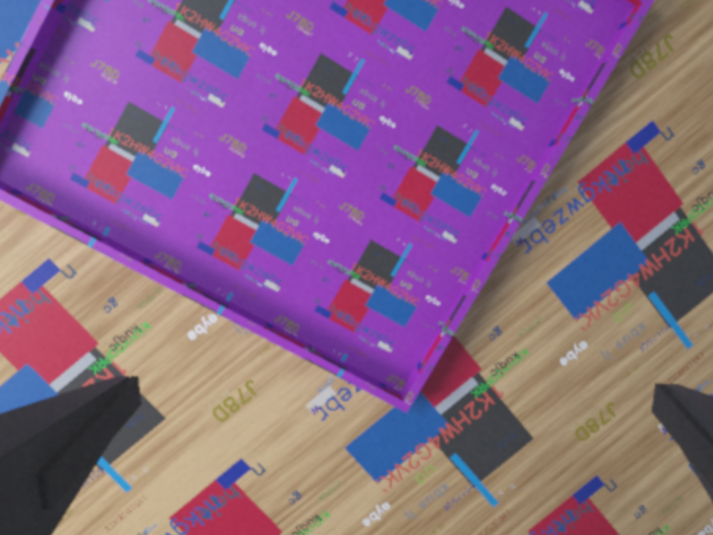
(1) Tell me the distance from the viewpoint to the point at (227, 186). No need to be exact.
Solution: 0.34 m
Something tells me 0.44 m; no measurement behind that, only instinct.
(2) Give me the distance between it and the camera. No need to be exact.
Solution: 0.34 m
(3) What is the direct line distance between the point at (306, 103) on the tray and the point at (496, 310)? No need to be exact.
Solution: 0.16 m
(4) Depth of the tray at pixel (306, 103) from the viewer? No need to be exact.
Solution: 0.34 m
